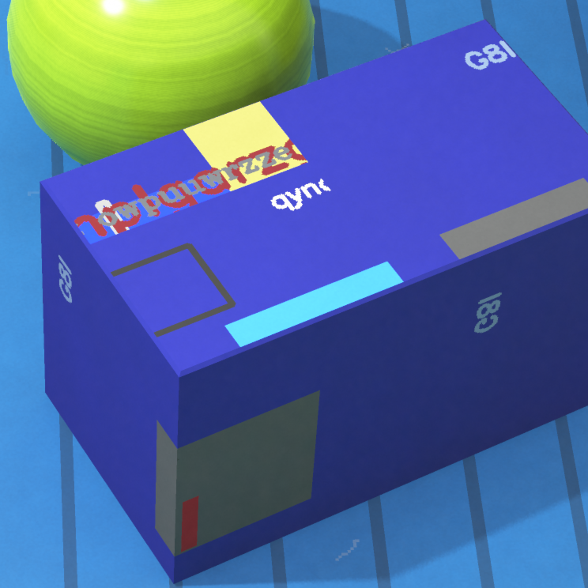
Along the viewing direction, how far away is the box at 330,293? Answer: Approximately 0.61 metres.
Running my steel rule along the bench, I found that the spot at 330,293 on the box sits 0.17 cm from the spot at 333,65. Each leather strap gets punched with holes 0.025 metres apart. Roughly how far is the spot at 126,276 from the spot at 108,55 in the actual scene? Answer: About 0.09 metres apart.
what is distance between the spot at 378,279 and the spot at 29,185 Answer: It's about 0.15 metres.
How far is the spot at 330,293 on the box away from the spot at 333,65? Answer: I think there's been a mix-up: it looks like 0.17 metres, not 0.17 cm.
